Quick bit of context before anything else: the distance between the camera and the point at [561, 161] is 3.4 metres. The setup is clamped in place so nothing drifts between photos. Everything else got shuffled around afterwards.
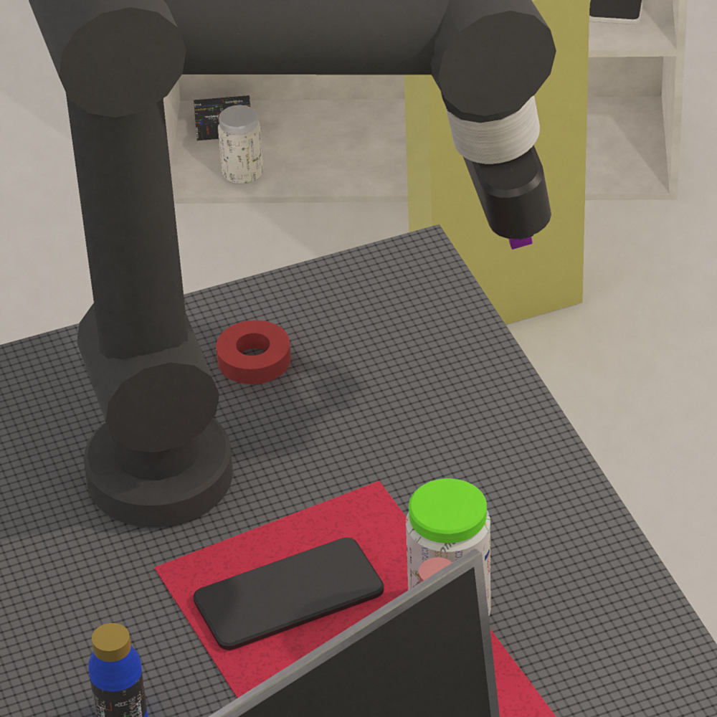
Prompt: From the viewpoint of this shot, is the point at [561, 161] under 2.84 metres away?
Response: no

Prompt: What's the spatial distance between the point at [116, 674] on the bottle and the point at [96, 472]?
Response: 0.26 metres

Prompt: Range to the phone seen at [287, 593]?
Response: 2.13 metres

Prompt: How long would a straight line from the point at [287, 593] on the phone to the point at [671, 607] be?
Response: 0.3 metres

